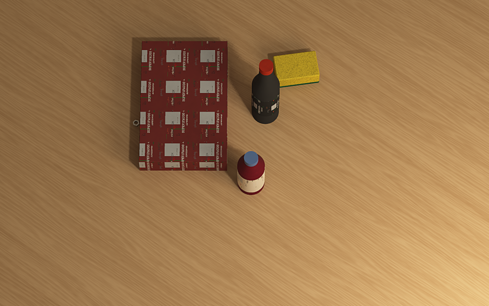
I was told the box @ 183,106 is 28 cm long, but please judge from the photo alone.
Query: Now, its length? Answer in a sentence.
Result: The span of the box @ 183,106 along its longest direction is 30 cm.
